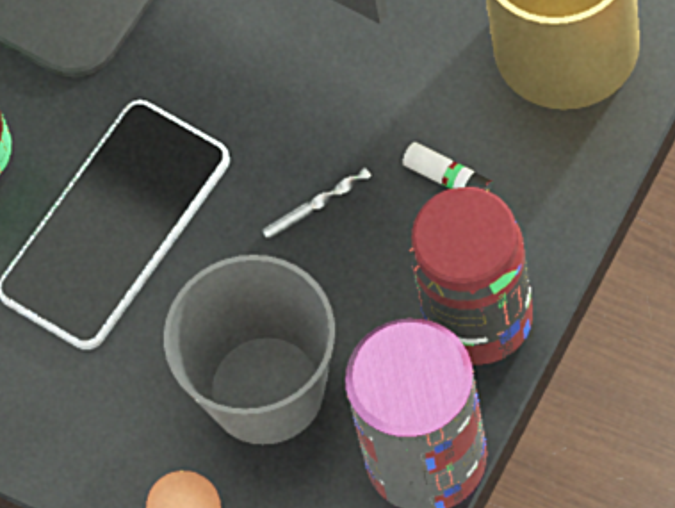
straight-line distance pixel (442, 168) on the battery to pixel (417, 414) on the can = 0.22 metres
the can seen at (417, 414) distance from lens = 2.23 metres
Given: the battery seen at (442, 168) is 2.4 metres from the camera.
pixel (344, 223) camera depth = 2.41 metres
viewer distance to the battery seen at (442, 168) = 2.4 metres
